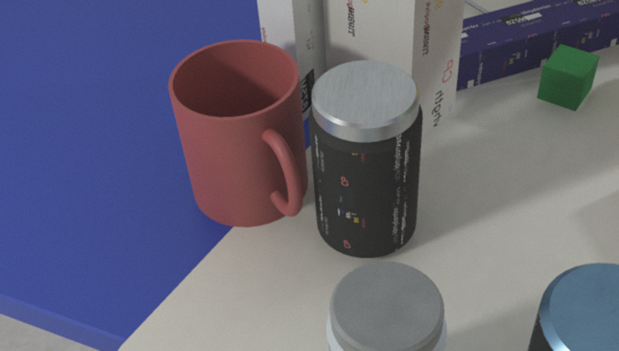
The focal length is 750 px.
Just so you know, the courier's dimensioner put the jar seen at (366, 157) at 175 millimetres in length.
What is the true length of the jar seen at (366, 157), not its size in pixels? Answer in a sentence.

Along its longest axis, the jar seen at (366, 157) measures 175 millimetres.

